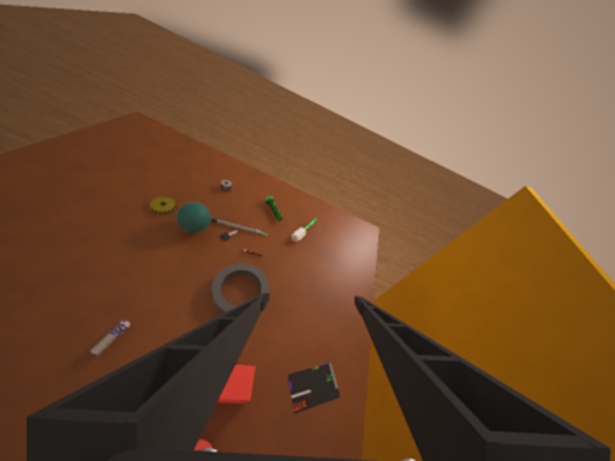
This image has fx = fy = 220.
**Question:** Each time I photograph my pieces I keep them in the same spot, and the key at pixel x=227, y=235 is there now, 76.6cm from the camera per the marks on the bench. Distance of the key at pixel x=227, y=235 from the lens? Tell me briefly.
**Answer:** It's 76.6cm.

